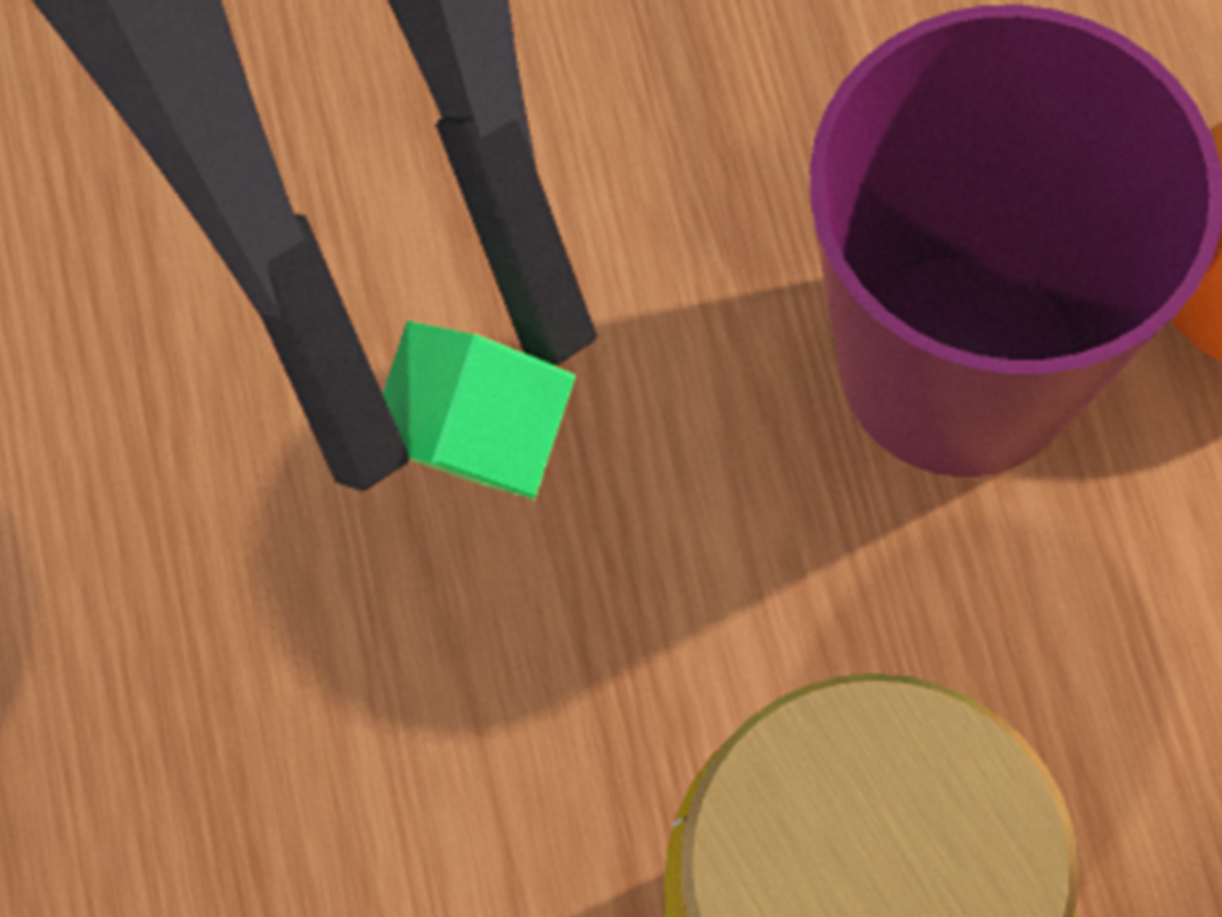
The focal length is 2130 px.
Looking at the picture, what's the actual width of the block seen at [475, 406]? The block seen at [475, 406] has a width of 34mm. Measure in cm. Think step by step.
True span = 3.4 cm (your figure)
There's nothing to calculate: the width is 3.4 cm.
